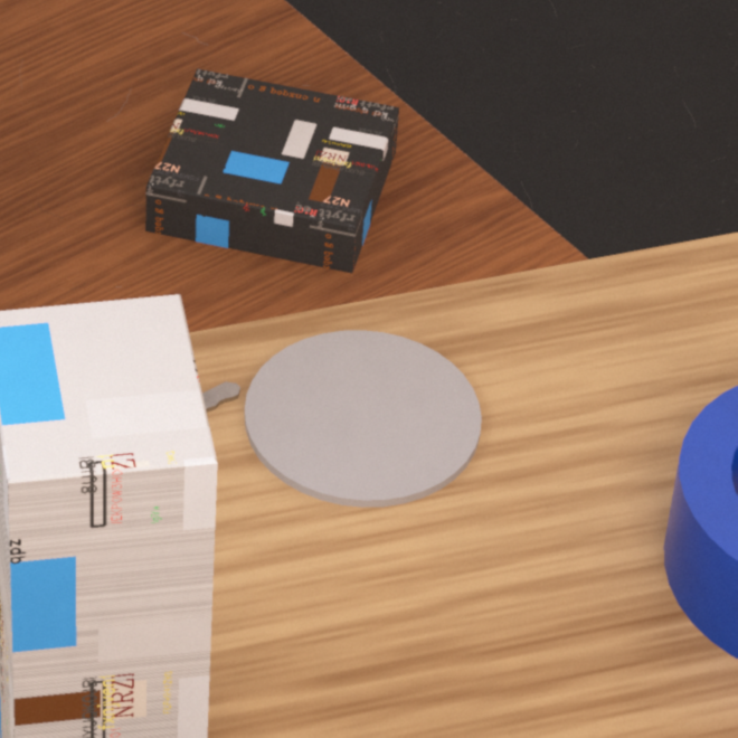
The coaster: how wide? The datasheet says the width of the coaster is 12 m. Roughly 0.09 m. The 12 m figure must have the wrong number or unit.
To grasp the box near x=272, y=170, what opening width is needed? 0.09 m.
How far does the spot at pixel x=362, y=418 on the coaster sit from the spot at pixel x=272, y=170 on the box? 0.13 m.
